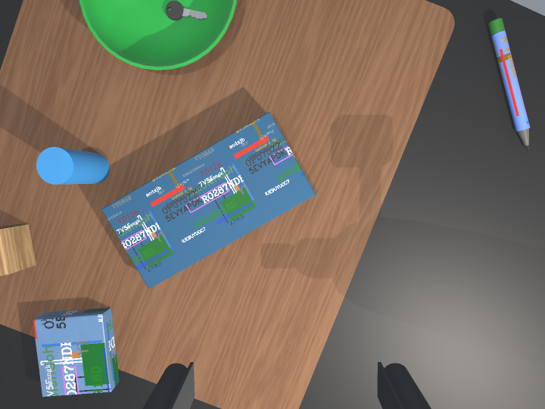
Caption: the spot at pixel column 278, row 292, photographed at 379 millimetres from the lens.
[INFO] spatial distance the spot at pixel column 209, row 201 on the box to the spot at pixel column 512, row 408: 375 millimetres.
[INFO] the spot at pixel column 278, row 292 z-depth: 379 millimetres.
